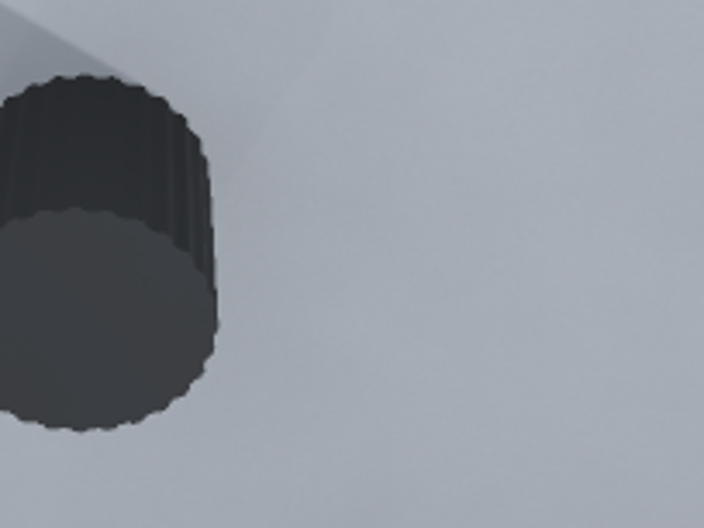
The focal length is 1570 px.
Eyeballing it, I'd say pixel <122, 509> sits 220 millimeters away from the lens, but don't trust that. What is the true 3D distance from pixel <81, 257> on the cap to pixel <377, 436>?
71 millimeters
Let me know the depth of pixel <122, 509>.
226 millimeters
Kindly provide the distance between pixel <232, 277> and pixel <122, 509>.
44 millimeters
